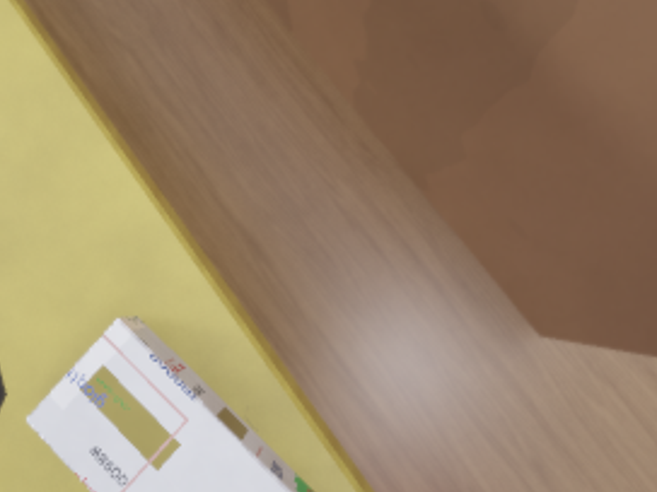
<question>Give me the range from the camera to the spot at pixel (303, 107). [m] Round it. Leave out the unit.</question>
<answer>1</answer>
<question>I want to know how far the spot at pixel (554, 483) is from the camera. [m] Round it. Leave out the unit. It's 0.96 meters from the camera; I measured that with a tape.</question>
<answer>0.96</answer>
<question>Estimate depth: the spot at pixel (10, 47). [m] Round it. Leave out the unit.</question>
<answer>0.24</answer>
